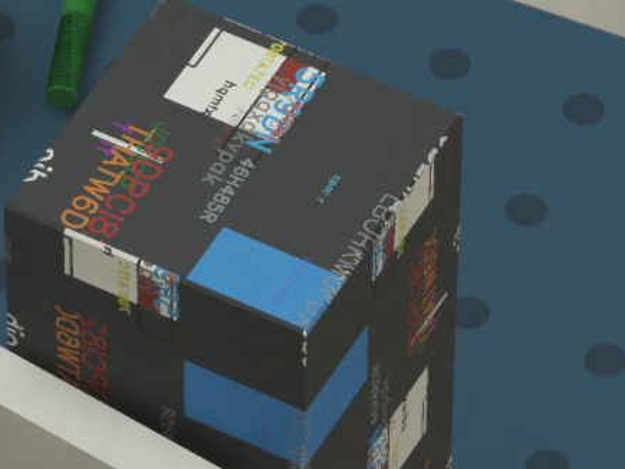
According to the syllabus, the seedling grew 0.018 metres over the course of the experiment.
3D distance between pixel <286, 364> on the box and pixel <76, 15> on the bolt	0.34 metres
